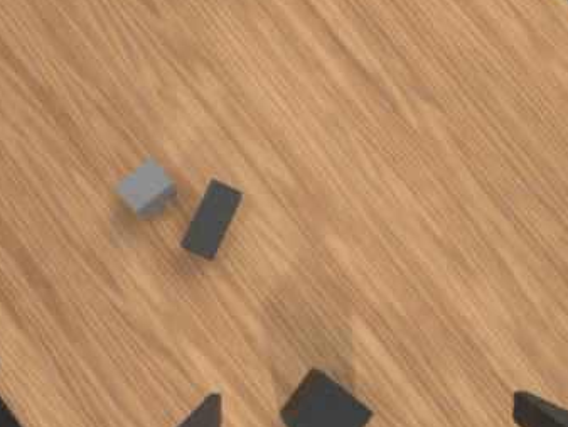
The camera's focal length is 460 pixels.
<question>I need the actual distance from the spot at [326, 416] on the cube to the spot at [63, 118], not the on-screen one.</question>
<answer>Approximately 31.4 cm.</answer>
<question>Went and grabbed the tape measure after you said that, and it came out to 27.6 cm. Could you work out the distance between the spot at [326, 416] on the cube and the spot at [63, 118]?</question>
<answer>27.6 cm.</answer>
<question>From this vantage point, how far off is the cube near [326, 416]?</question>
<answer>Approximately 28.1 cm.</answer>
